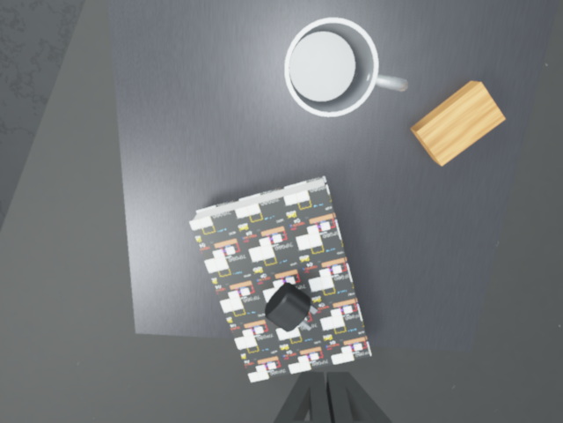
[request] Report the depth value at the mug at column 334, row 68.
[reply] 413 millimetres
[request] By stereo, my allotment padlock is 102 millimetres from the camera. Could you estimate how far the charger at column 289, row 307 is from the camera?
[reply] 427 millimetres
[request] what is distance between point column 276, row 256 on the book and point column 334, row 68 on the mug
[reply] 203 millimetres
